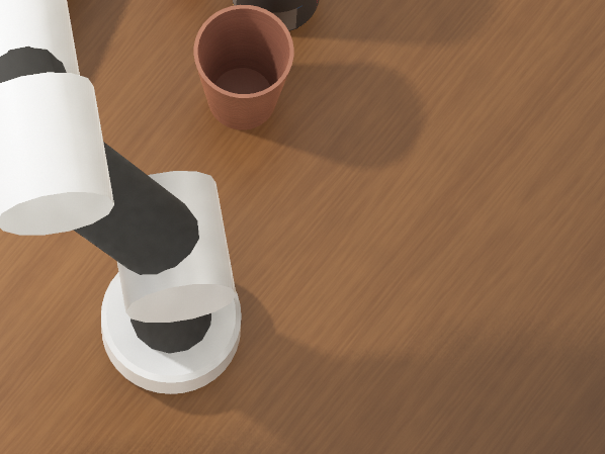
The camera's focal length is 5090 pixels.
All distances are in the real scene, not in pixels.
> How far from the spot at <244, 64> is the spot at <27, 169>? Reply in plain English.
Between the spot at <27, 169> and the spot at <244, 64>, the distance is 1.7 feet.
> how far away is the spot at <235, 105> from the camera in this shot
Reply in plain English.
The camera is separated from the spot at <235, 105> by 12.1 feet.
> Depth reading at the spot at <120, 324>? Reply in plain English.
Relative to the camera, the spot at <120, 324> sits at a depth of 12.1 feet.
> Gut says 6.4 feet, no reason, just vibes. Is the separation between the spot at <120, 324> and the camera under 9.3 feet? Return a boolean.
False
